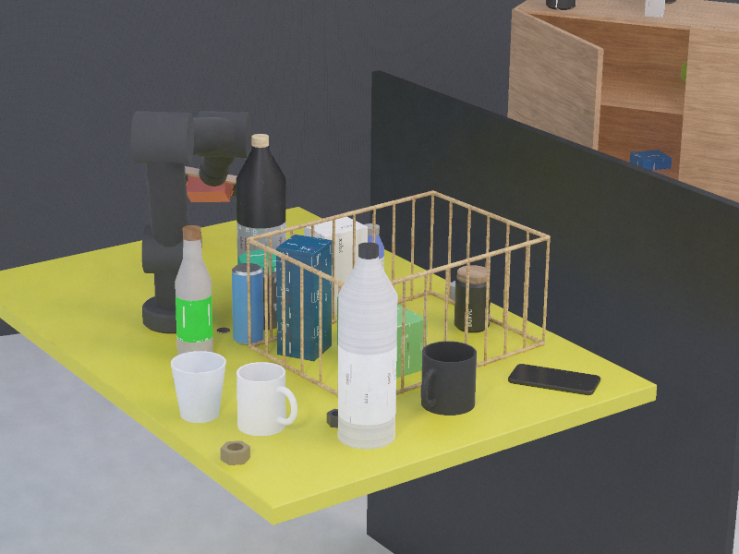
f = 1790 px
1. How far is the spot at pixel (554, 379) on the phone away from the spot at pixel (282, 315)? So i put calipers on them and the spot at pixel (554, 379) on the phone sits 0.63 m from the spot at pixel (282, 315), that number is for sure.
0.63 m
